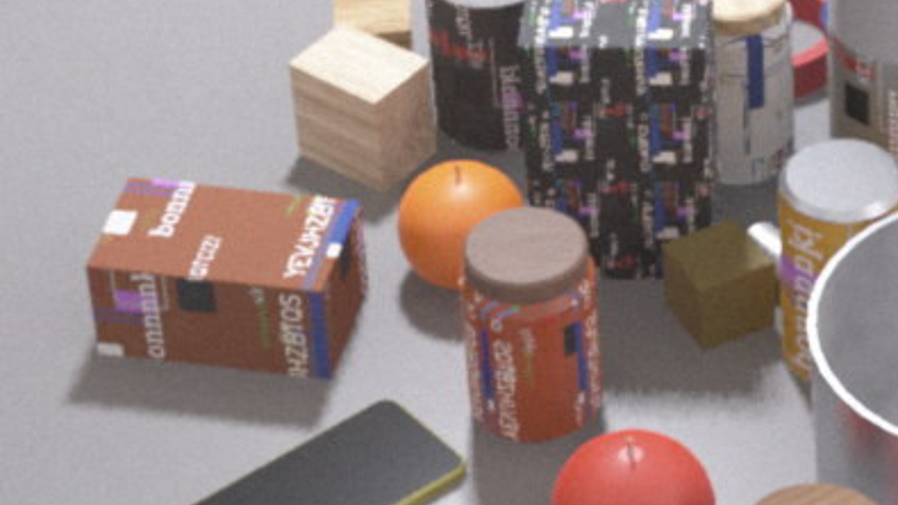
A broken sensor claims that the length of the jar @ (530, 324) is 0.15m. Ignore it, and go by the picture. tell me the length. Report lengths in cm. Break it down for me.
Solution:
Distance from the camera ≈ 209.1 cm
Opposite edges: (522, 207), (537, 439)
Size in pixels = √((537 - 522)² + (439 - 207)²) = 232 px
Focal length ≈ 4080 px
True size = distance from the camera × size in pixels / focal length = 209.1 × 232 / 4080 = 11.9 cm
